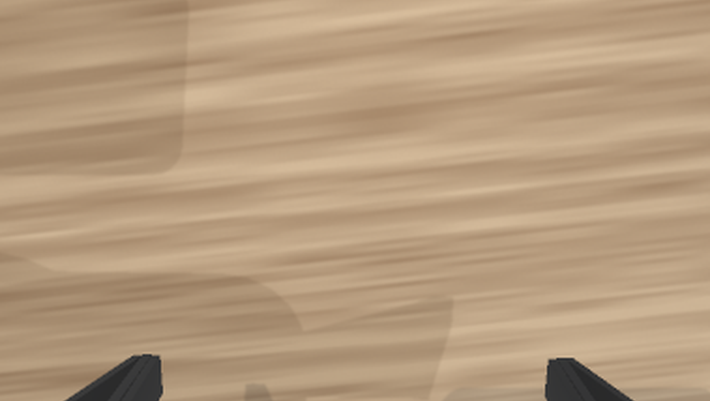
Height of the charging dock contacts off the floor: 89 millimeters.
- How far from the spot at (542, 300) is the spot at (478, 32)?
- About 69 millimeters apart.
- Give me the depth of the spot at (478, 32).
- Somewhere near 157 millimeters.
